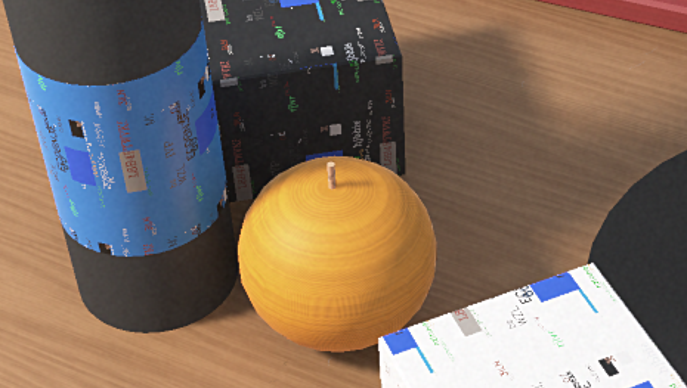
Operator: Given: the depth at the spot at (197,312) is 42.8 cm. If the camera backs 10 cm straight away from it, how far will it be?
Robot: 52.8 cm
